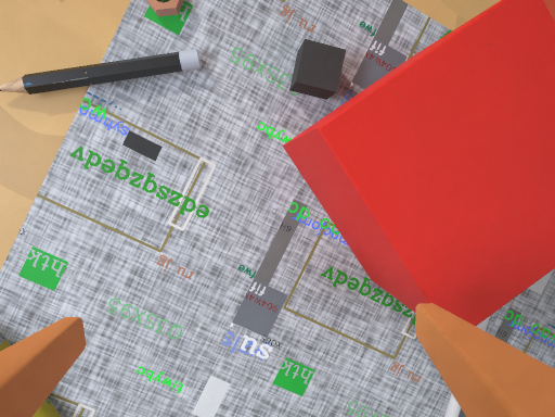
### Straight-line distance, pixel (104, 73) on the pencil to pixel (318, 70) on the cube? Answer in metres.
0.115 m

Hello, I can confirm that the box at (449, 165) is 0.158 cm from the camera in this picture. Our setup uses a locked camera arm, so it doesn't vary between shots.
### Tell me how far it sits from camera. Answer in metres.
Roughly 0.158 m. The 0.158 cm figure must have the wrong number or unit.

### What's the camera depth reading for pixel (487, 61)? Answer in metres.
0.156 m

